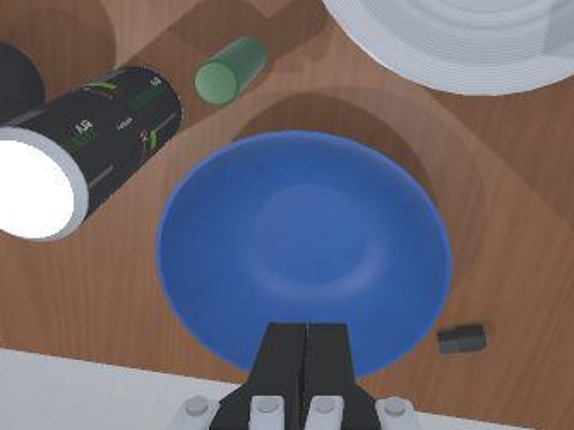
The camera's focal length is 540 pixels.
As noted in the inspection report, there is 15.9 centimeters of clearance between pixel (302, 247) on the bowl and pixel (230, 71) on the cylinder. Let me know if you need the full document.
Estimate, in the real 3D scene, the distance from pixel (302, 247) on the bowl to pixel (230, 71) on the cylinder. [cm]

15.9 centimeters, going by the figure you gave.

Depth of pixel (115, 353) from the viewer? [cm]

46.2 centimeters from the camera.

